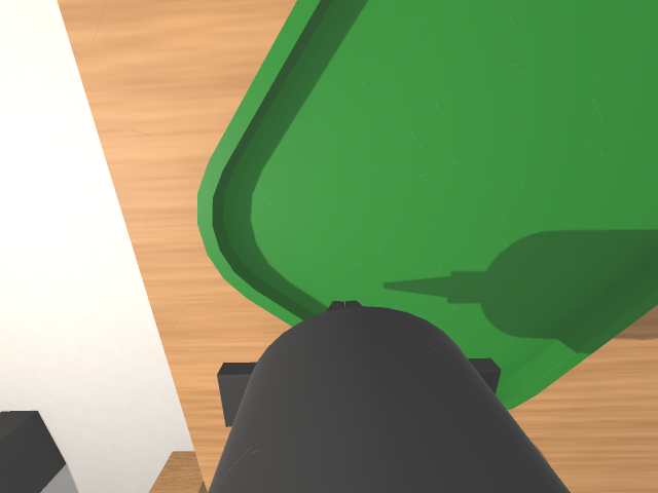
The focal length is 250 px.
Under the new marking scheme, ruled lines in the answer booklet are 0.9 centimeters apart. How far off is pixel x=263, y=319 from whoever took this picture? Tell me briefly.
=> It's roughly 17.1 centimeters from the lens.
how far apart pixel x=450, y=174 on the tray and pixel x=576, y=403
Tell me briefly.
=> approx 20.6 centimeters
